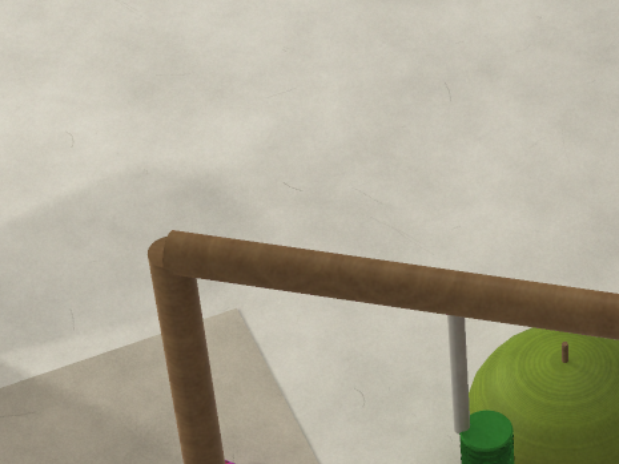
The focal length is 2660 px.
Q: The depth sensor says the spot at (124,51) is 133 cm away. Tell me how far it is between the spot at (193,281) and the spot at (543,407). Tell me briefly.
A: 50.4 cm
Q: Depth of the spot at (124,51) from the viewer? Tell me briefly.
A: 133 cm.
